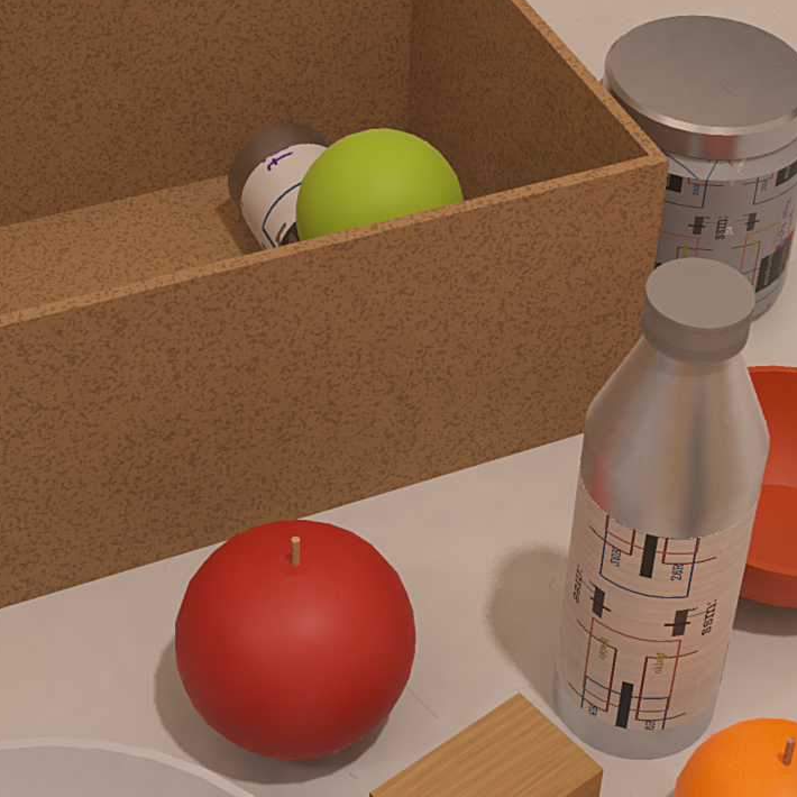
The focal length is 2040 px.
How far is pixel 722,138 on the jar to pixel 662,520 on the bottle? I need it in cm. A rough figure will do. 21 centimeters
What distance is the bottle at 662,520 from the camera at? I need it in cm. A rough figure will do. 58 centimeters
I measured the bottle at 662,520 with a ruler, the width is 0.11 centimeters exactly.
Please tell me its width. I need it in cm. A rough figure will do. 0.11 centimeters can't be right. It looks like about 5 centimeters.
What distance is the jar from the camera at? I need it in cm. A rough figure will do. 75 centimeters
